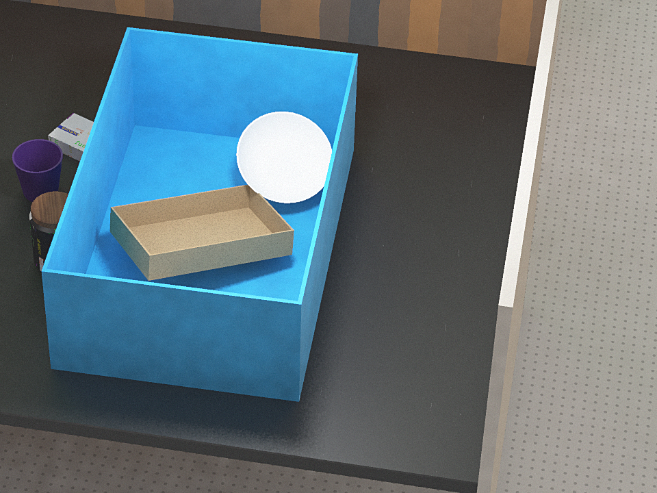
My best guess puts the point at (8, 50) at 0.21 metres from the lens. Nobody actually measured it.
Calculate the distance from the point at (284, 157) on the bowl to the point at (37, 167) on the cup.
0.43 metres
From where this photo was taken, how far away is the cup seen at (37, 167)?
3.72 metres
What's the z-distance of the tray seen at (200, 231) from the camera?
3.6 metres
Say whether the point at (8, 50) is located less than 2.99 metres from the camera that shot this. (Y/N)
N
